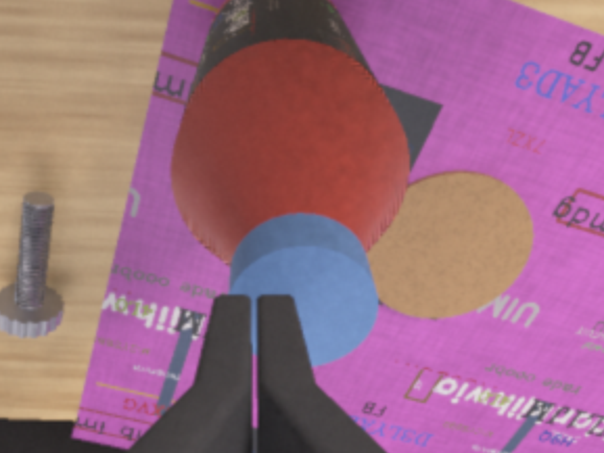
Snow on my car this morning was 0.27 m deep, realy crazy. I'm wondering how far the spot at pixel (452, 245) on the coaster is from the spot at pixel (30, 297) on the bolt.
About 0.237 m
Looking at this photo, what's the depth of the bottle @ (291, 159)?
About 0.14 m
